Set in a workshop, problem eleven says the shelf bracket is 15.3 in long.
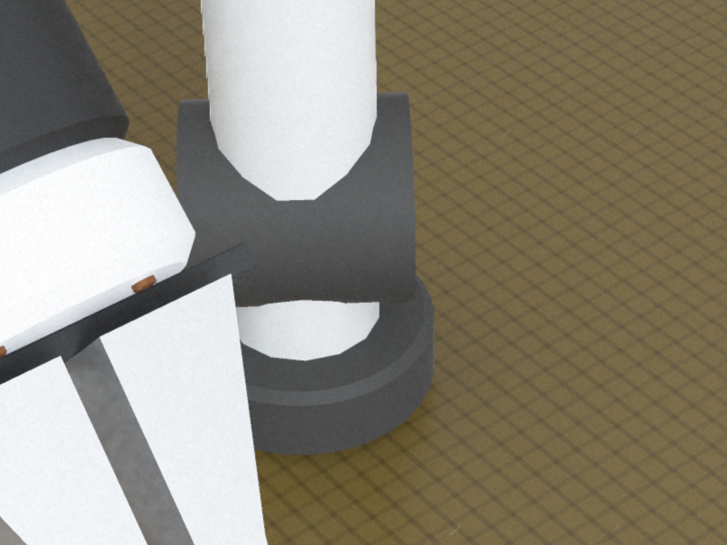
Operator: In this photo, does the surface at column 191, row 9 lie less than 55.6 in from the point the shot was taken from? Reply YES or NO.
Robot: YES
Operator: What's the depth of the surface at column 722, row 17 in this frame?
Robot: around 43.5 in
